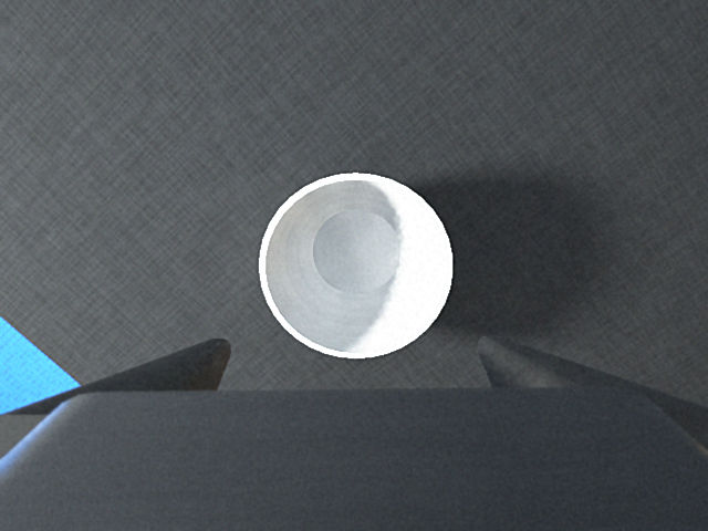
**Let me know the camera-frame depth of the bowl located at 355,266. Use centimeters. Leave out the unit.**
25.7

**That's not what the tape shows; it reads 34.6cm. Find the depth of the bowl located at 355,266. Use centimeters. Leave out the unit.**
34.6

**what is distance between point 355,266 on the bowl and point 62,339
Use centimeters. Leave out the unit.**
26.8

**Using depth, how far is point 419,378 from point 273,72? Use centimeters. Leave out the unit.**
27.8

